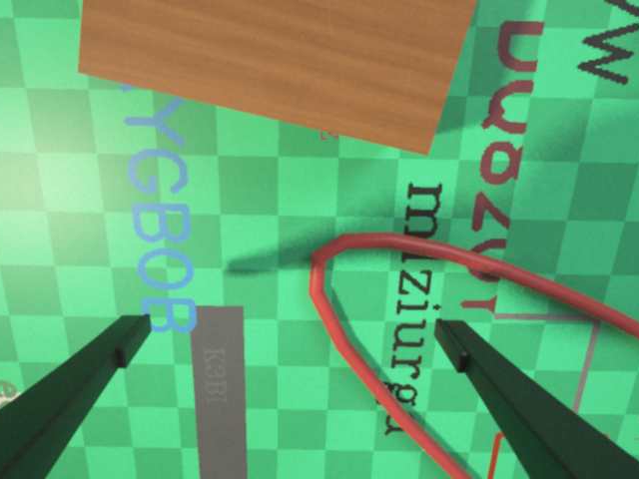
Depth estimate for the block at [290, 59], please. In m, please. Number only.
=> 0.102
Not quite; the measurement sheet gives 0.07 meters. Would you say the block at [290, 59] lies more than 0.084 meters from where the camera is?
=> no
